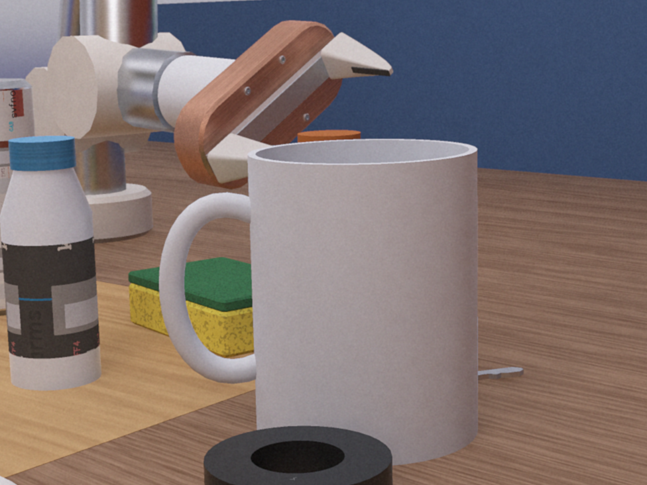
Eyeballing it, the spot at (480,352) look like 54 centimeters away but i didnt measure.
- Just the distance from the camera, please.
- roughly 61.7 centimeters
